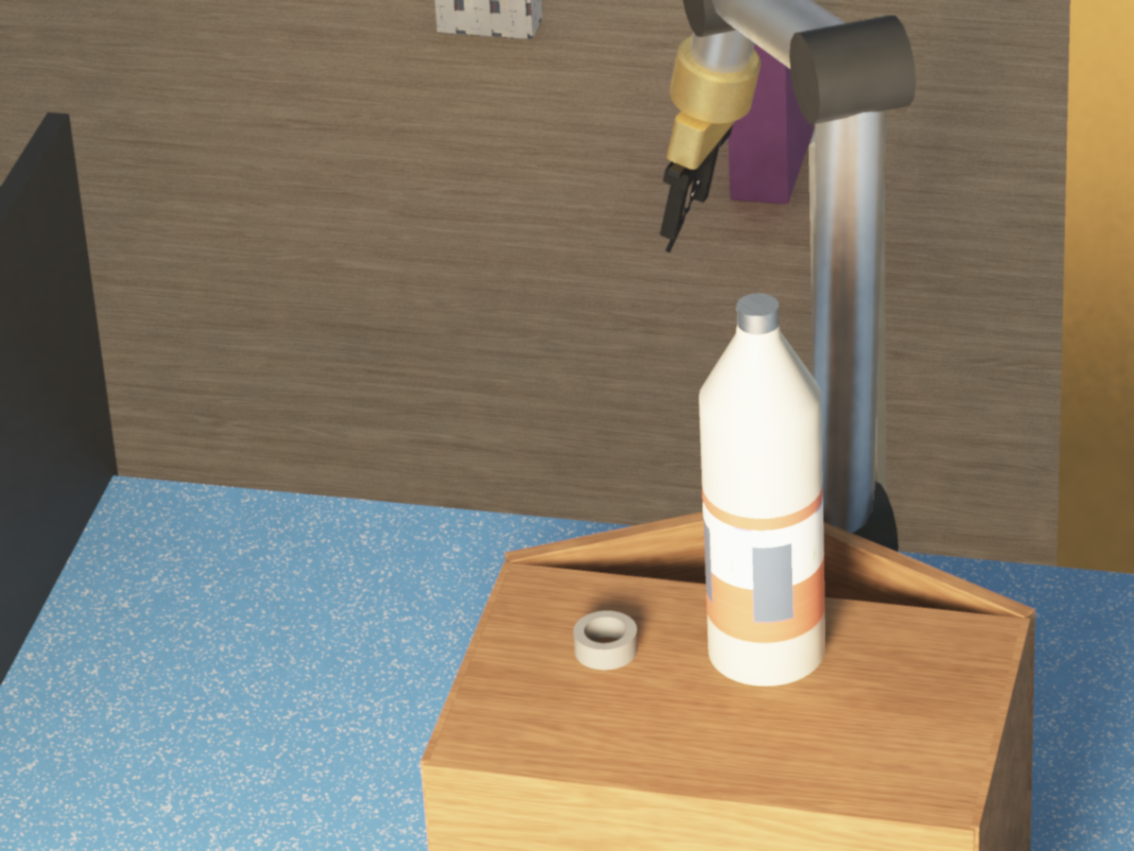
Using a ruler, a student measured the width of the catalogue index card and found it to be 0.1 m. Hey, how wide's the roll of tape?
around 0.05 m

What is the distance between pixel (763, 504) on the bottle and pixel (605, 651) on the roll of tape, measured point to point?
around 0.19 m

